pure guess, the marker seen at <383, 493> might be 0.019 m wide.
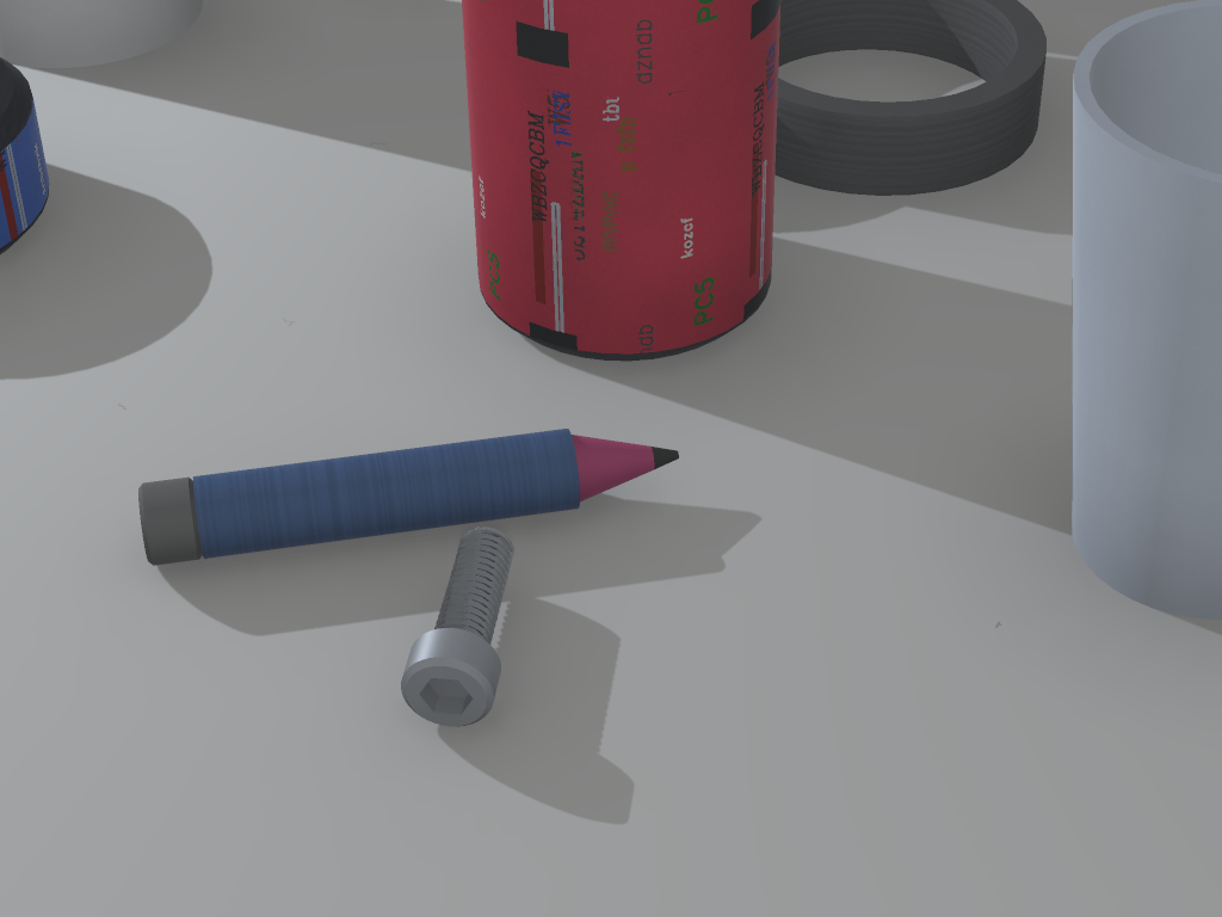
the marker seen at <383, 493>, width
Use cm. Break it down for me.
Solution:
Depth ~ 49.0 cm
Edge pixels: (404, 449), (415, 529)
Span in the image = sqrt((415 - 404)**2 + (529 - 449)**2) = 81 px
Focal length ~ 2260 px
Real span = depth * span in the image / focal length = 49.0 * 81 / 2260 = 1.8 cm
